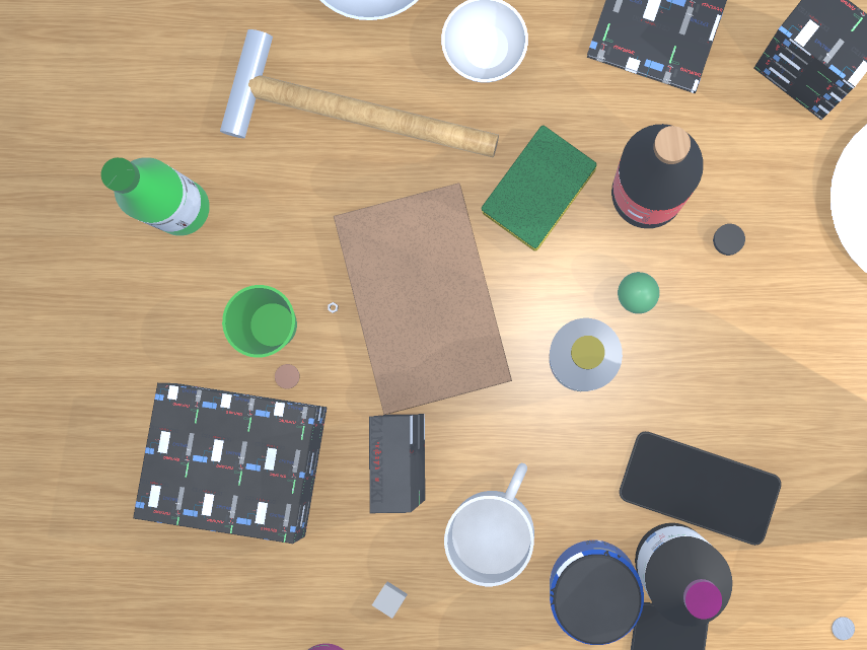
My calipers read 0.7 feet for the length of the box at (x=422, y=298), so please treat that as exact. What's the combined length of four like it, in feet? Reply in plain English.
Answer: That comes to 2.8 feet.
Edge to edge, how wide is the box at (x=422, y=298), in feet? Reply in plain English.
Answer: 0.4 feet wide.
